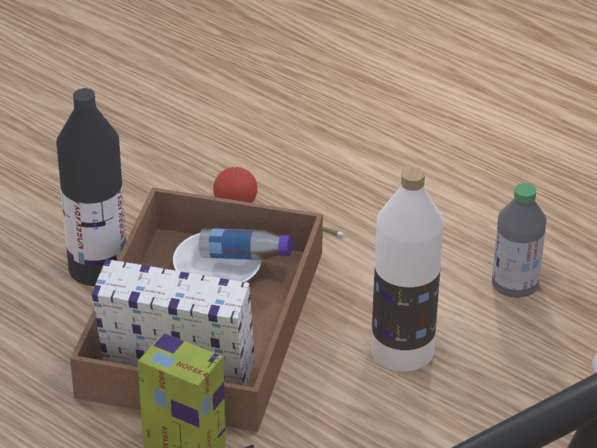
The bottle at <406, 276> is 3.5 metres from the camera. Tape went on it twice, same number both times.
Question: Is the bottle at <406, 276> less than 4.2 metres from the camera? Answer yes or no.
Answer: Yes

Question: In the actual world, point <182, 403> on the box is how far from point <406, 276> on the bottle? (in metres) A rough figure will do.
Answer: About 0.5 metres

